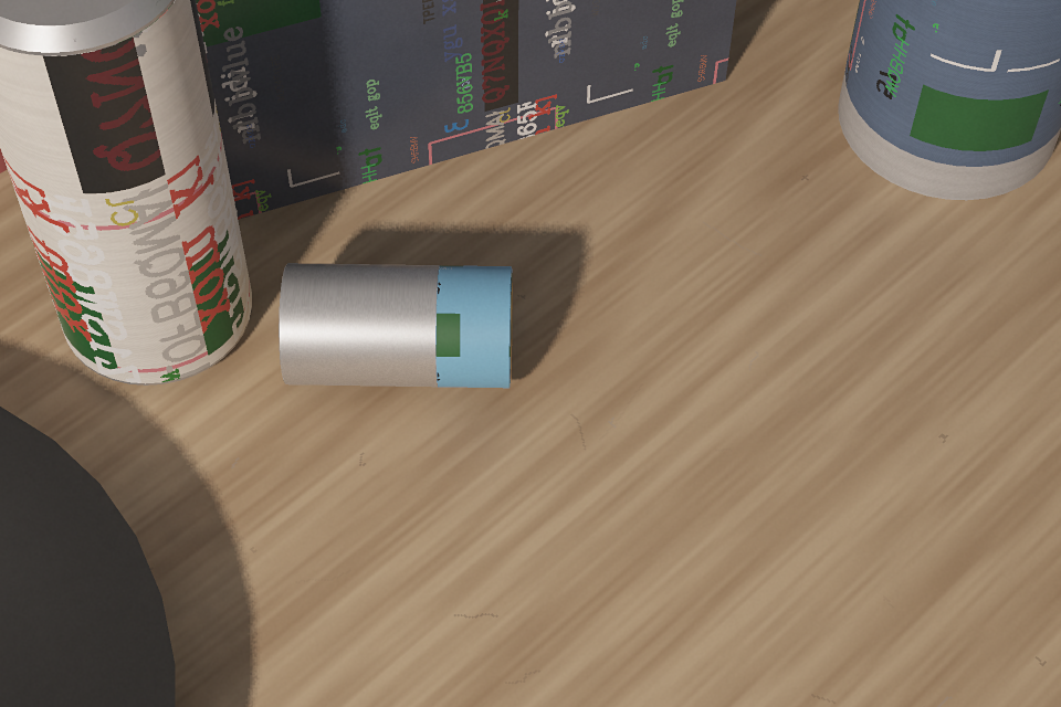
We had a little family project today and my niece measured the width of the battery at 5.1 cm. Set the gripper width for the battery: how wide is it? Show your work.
Physical size = 5.1 cm (given)
There's nothing to calculate: the width is 5.1 cm.
